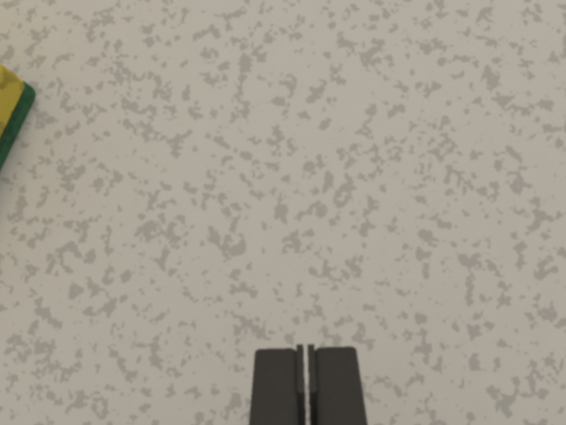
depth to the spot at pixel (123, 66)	178 mm
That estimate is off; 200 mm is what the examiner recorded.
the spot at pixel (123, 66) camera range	200 mm
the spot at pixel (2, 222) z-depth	194 mm
